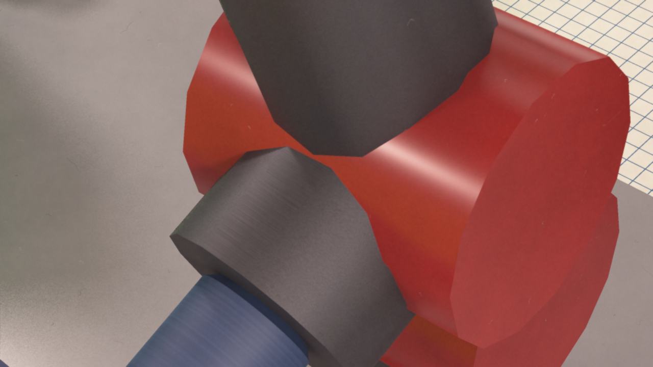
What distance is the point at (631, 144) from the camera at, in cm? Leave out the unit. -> 216.3
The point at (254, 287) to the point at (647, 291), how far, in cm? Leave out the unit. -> 36.9
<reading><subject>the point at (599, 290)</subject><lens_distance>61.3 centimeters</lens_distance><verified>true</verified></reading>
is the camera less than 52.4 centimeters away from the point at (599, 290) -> Nope
